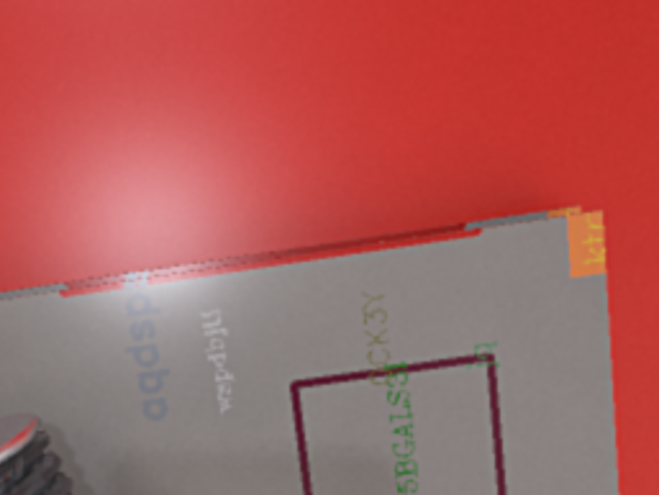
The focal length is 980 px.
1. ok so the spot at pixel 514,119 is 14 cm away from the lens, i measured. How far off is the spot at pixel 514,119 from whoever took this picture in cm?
14
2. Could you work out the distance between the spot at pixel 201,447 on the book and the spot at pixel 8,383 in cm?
2.8
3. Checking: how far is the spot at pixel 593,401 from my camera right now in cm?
13.9
